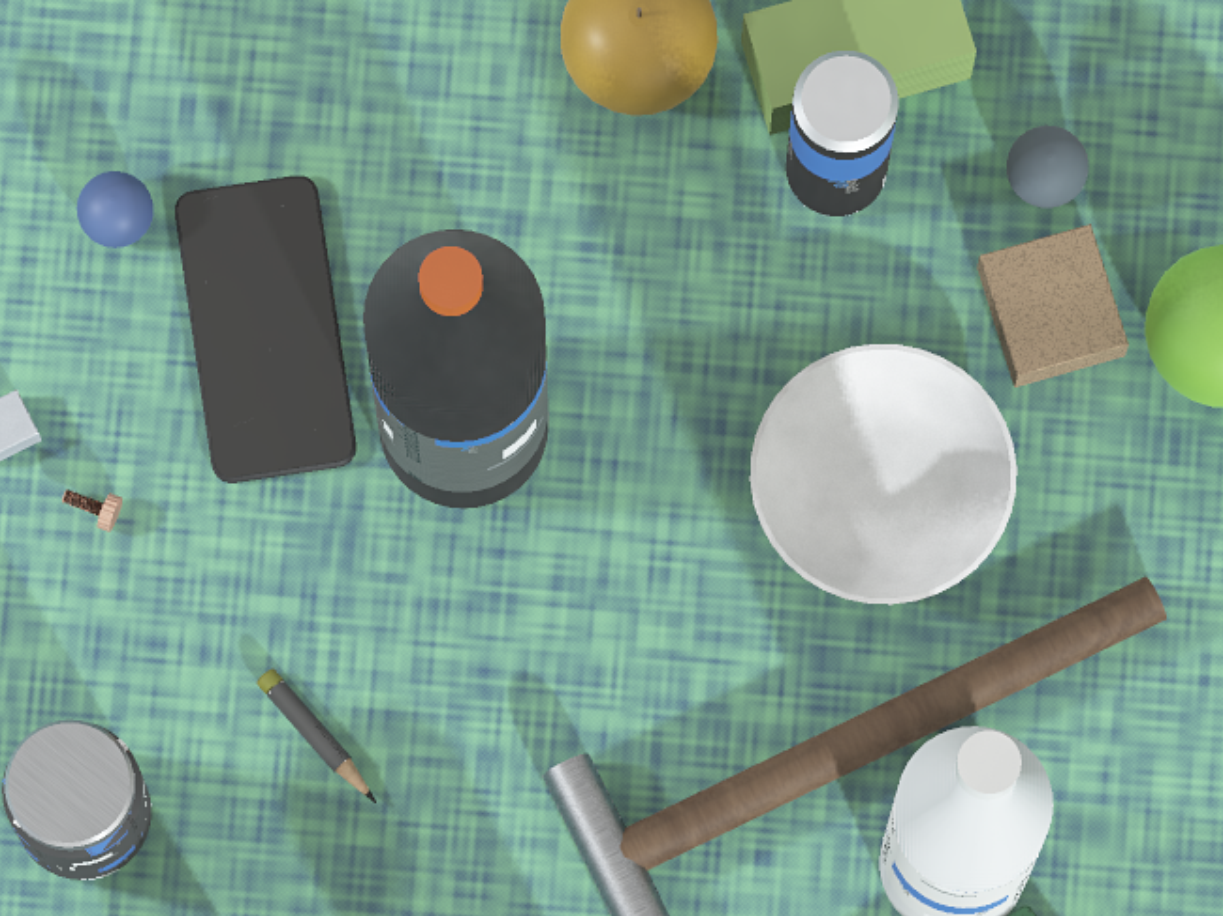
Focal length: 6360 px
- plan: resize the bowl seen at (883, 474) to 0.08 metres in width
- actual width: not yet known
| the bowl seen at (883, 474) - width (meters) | 0.14 |
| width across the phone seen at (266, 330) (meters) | 0.07 |
